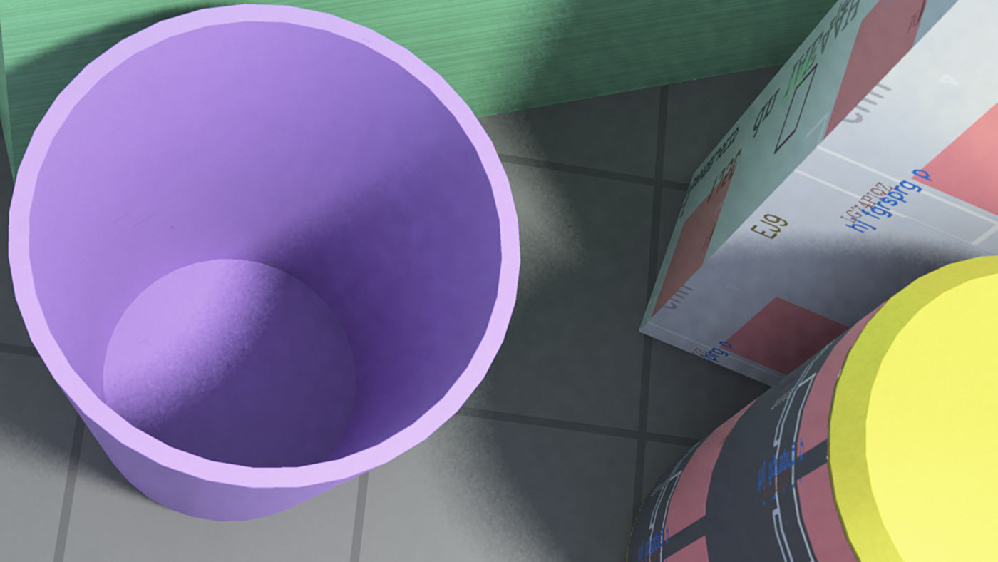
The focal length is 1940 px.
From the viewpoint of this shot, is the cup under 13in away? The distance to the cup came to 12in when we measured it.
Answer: Yes
